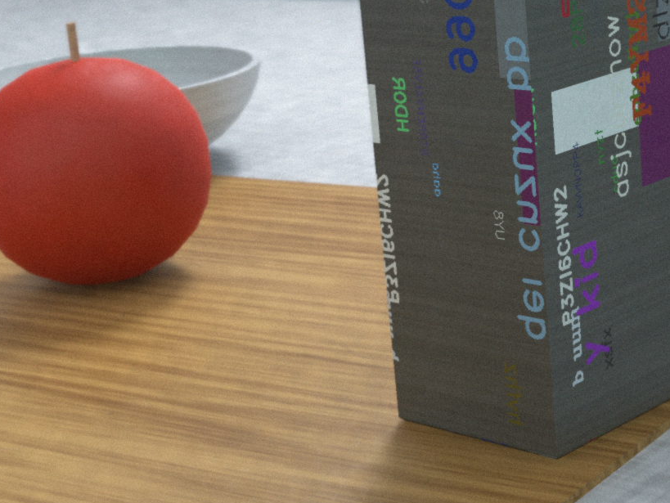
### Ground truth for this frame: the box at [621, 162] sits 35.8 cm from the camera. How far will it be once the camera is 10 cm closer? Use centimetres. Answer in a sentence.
It works out to 25.8 cm.

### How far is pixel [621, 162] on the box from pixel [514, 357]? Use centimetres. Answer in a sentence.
It comes to 4.4 cm.

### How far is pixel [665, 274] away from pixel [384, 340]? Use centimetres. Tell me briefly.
Straight line: 8.7 cm.

